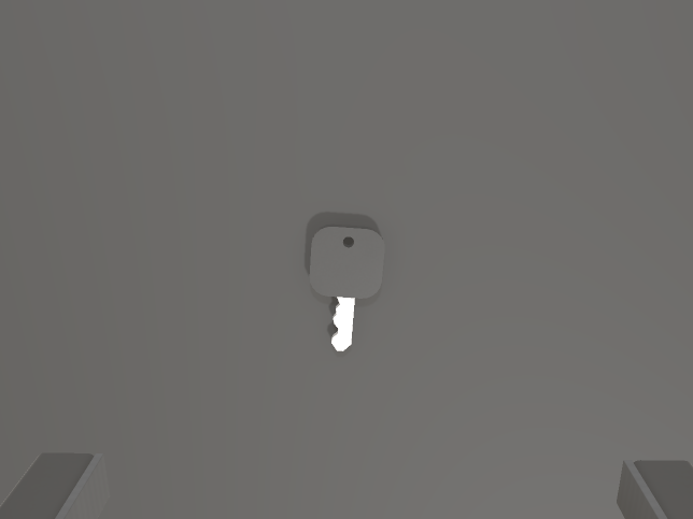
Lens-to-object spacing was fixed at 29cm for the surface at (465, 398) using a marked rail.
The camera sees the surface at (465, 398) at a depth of 29cm.
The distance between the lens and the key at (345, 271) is 27cm.
